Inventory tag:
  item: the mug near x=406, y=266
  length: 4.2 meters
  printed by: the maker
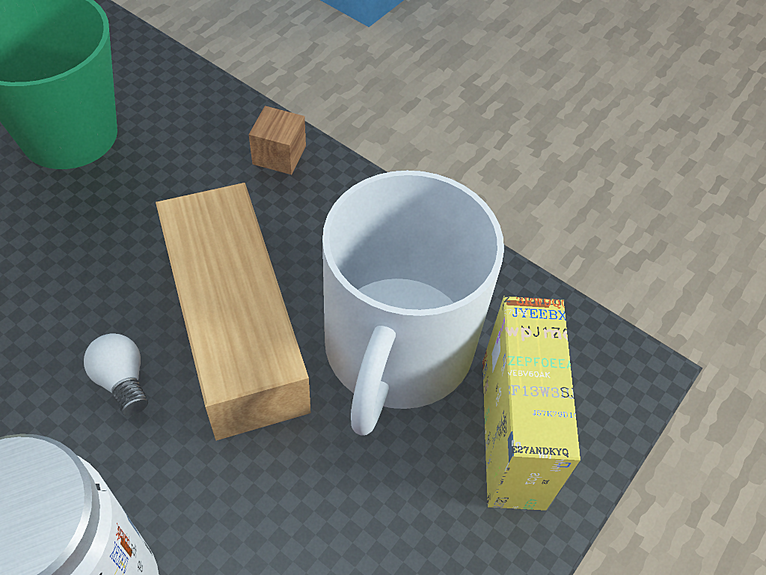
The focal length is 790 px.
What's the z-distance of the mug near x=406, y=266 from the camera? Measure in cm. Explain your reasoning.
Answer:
4.2 meters can't be right, so I'll go by the picture.
Real span ≈ 12.1 cm
Opposite edges: (411, 170), (416, 406)
Apparent span = √((416 - 411)² + (406 - 170)²) = 236 px
Distance = focal length × real span / apparent span = 790 × 12.1 / 236 = 40.5 cm
